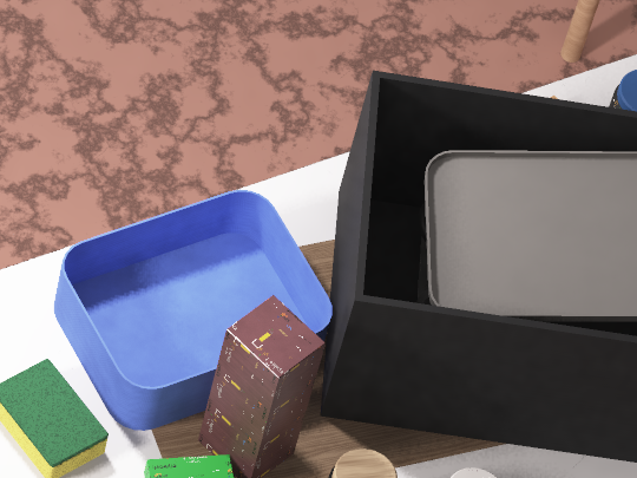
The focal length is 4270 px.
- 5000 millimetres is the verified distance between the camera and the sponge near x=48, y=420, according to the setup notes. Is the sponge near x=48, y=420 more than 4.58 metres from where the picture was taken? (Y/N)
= Y.
